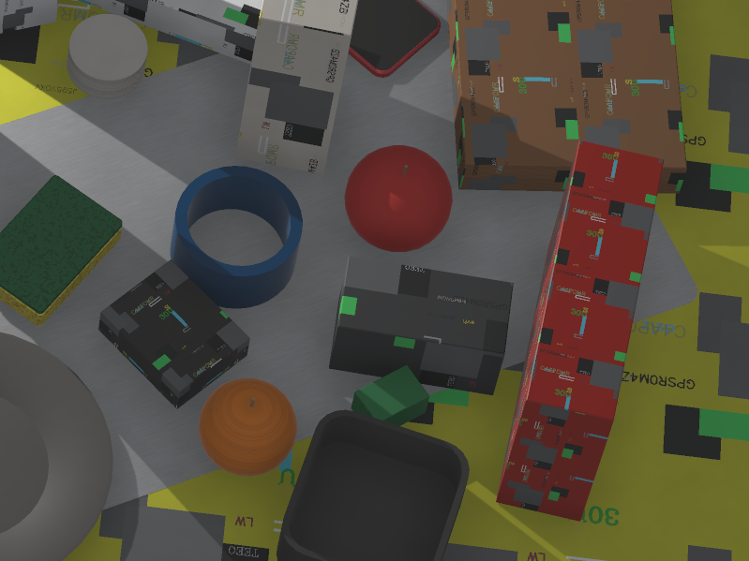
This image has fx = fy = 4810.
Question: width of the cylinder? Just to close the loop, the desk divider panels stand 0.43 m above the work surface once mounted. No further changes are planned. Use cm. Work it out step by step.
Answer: Distance: about 360.1 cm
Edges: (67, 56), (146, 56)
Size in pixels = 146 - 67 = 79 px
True size = distance * size in pixels / focal length = 360.1 * 79 / 4810 = 5.9 cm
